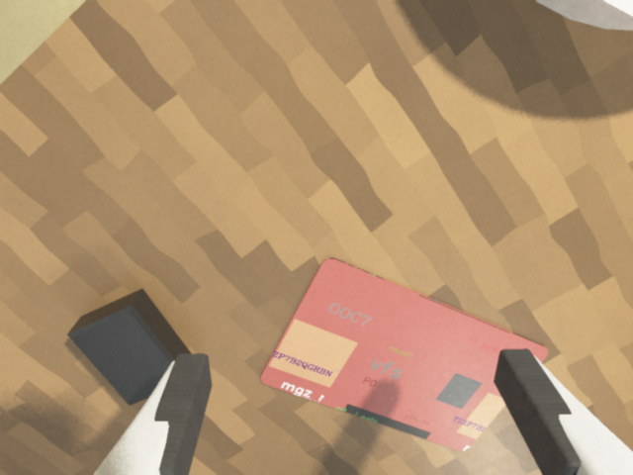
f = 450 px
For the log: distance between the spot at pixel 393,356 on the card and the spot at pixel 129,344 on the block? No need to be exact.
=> 8 cm
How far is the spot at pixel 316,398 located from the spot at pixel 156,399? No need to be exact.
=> 8 cm
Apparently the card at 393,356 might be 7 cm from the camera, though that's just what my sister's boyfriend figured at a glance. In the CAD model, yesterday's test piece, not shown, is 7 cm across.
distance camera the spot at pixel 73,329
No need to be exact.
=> 14 cm
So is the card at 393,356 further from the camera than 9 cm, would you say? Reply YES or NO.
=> YES
